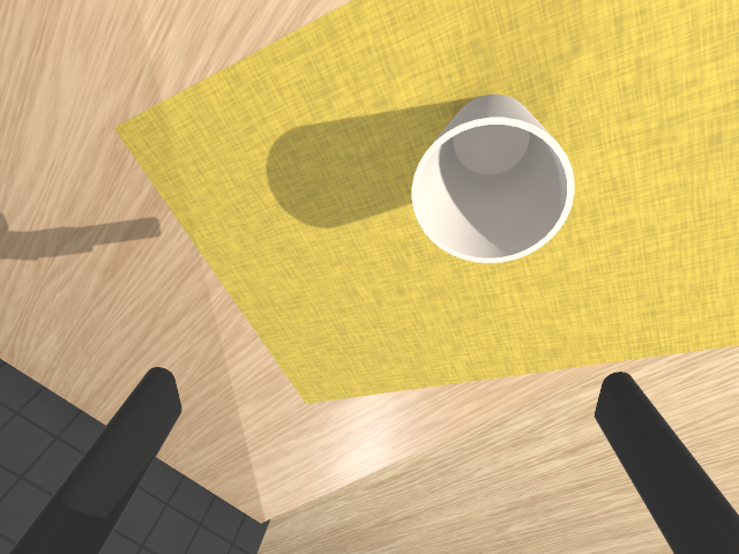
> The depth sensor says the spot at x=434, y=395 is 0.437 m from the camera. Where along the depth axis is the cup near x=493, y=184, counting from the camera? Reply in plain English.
The range from the camera to the cup near x=493, y=184 is 0.29 m.
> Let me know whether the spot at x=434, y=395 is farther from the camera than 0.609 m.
No
